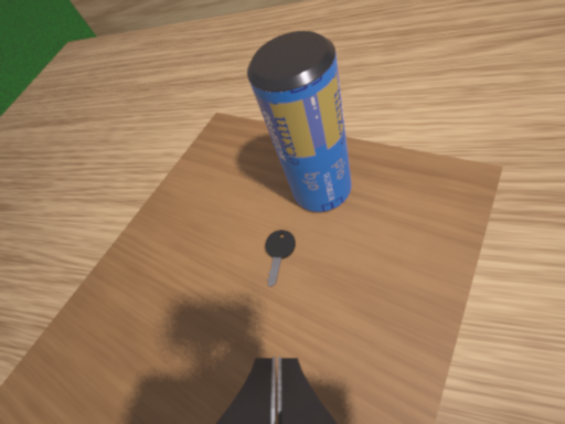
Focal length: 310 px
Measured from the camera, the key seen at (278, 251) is 26.3 cm away.
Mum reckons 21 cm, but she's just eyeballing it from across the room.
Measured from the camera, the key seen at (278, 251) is 26.3 cm away.
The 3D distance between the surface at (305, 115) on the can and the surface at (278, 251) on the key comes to 12 cm.
